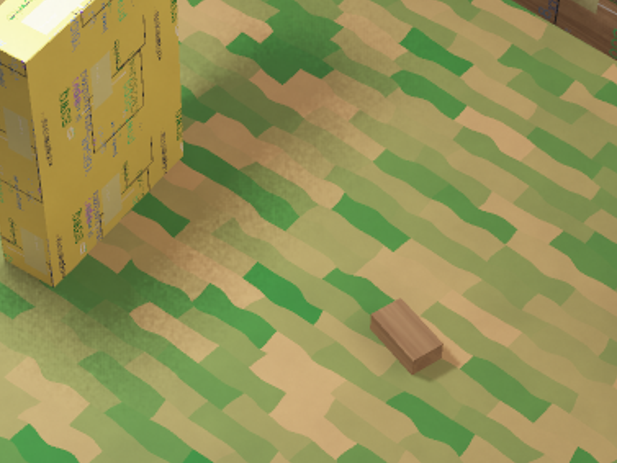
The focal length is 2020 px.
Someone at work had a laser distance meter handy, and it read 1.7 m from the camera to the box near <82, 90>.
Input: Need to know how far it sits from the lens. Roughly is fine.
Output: 1.7 m
